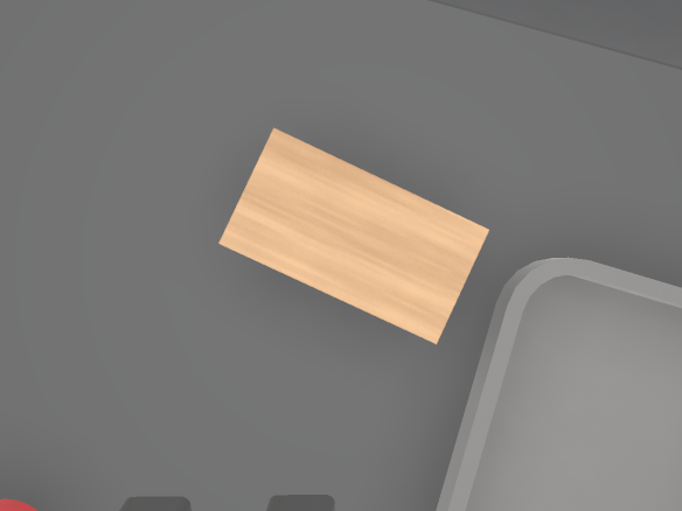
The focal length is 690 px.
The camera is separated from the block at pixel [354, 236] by 10 inches.
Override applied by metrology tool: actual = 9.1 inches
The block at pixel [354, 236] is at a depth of 9.1 inches.
